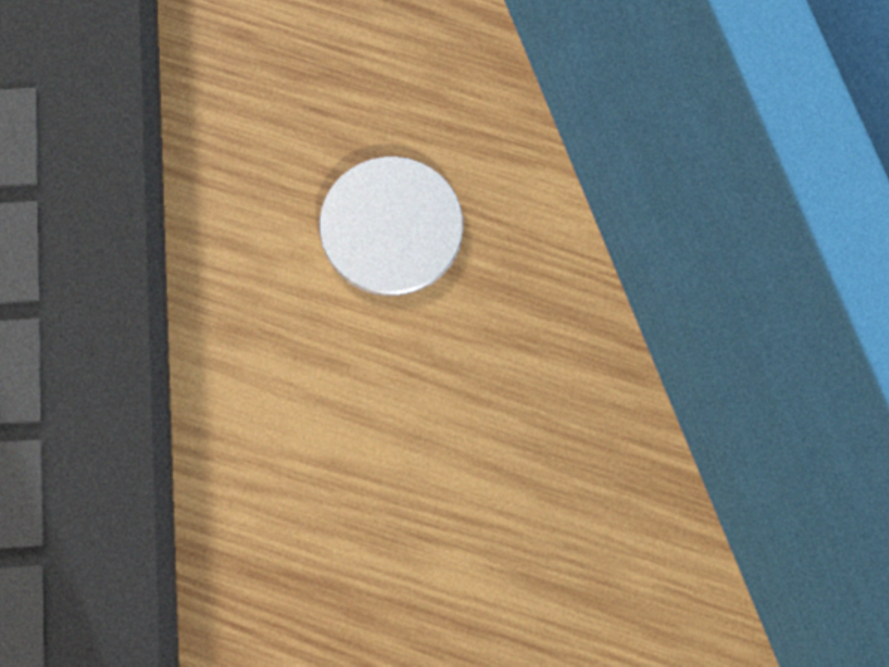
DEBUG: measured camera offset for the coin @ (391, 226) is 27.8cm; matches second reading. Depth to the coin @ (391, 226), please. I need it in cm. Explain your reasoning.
Distance = 27.8 cm (your figure)
No estimate is needed, so the answer is 27.8 cm.
